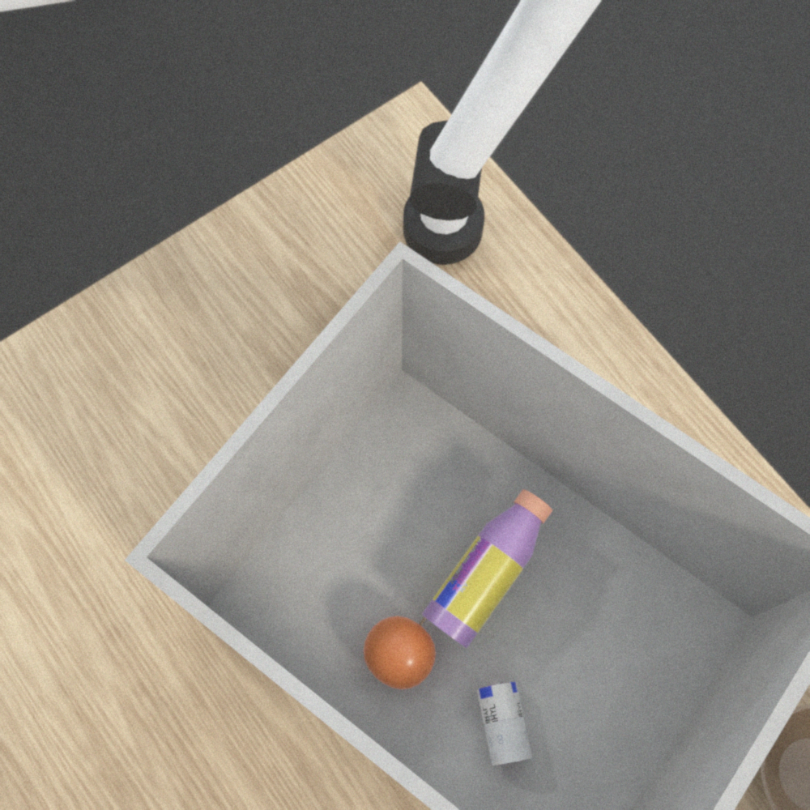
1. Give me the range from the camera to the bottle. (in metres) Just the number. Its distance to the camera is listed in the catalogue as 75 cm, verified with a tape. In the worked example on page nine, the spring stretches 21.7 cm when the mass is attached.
0.75
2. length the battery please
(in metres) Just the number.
0.057
